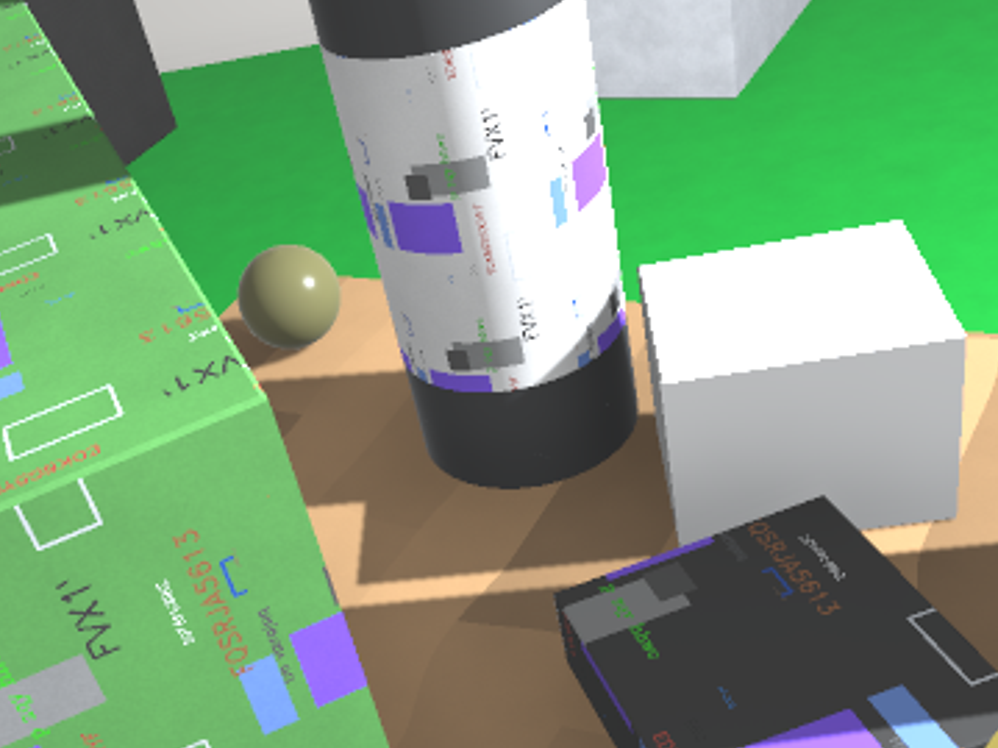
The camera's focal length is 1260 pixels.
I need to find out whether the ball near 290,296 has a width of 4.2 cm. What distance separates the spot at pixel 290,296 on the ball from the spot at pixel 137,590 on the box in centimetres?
About 33.9 centimetres

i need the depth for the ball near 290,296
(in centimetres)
About 50.1 centimetres

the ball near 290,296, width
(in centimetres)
About 4 centimetres

